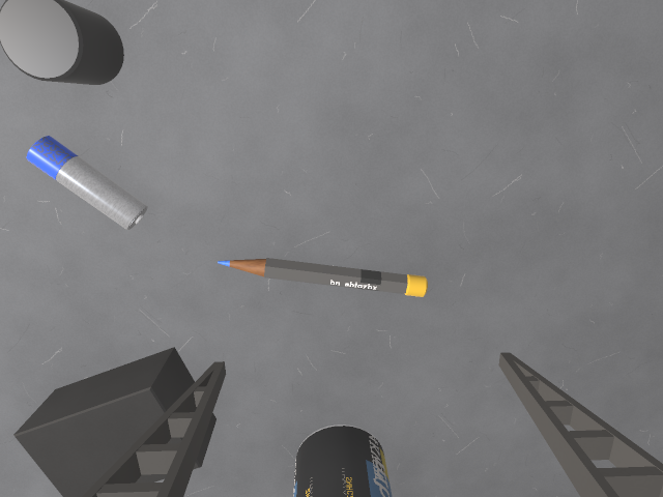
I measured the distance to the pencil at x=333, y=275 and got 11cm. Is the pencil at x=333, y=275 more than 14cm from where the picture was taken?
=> No.
